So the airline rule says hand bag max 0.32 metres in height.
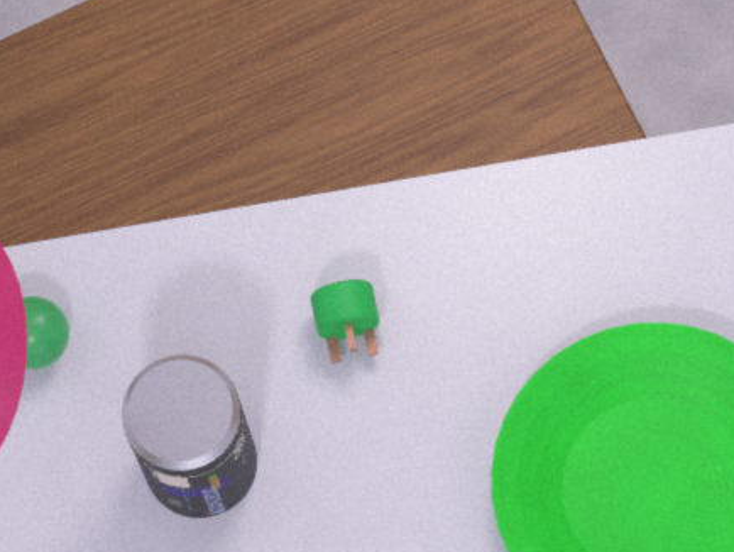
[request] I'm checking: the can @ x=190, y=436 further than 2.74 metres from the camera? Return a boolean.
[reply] false
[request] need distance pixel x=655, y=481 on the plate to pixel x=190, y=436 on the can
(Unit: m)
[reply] ~0.28 metres
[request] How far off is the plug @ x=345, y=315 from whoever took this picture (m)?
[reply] ~2.31 metres
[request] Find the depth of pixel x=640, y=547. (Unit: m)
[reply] ~2.3 metres
